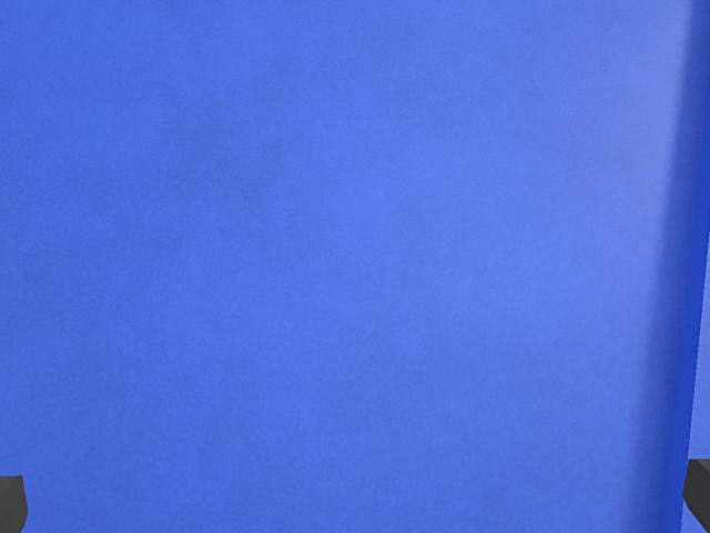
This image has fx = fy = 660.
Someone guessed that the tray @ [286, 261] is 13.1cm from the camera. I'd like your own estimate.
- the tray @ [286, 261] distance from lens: 15.4cm
